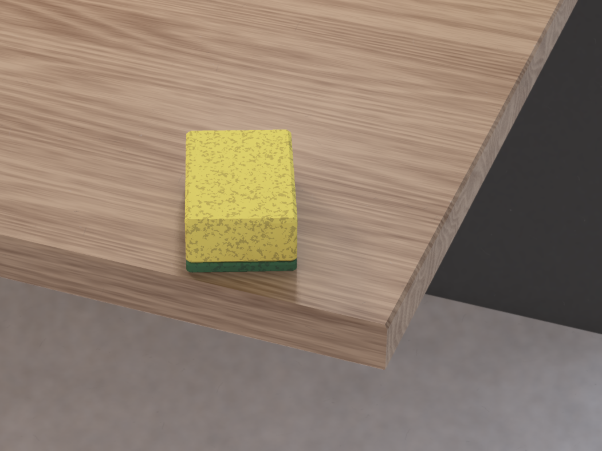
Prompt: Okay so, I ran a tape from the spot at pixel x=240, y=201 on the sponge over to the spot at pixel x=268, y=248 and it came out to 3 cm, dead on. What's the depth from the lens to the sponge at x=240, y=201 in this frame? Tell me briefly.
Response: Depth: 101 cm.

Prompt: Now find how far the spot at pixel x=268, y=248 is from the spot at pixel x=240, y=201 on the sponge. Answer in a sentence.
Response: That's given as 3 cm.

